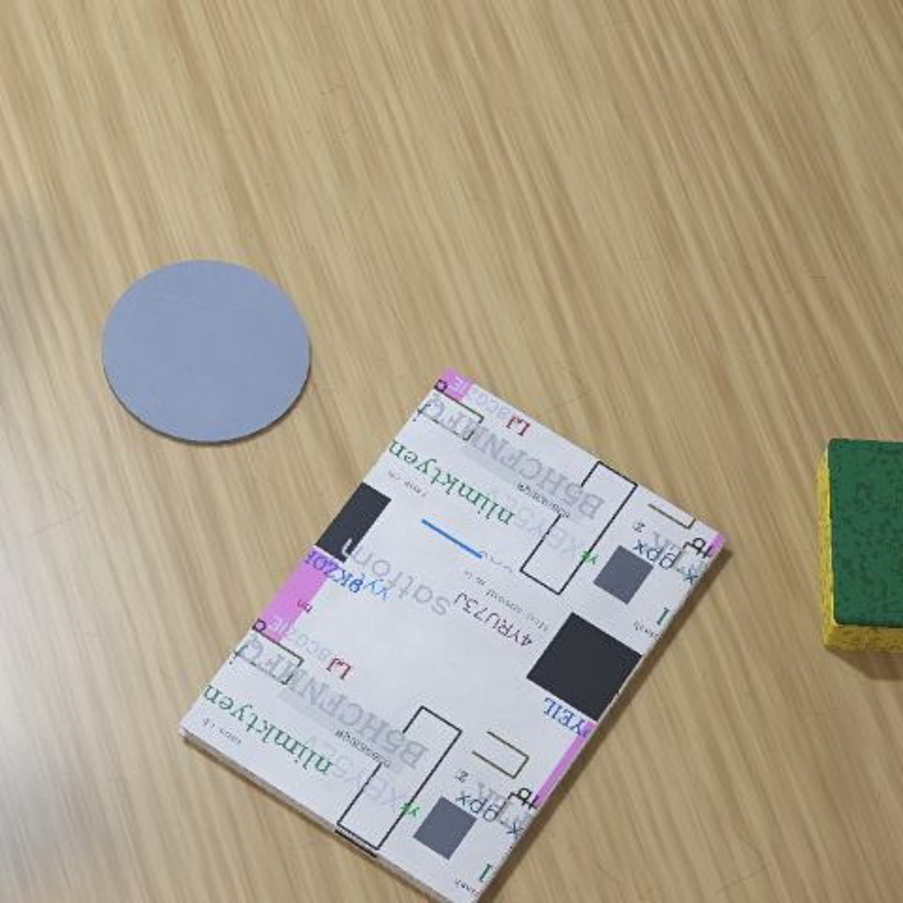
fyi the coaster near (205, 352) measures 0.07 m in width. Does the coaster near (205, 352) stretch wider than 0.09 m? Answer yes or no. no
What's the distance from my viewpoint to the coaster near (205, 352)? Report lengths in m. 1.27 m
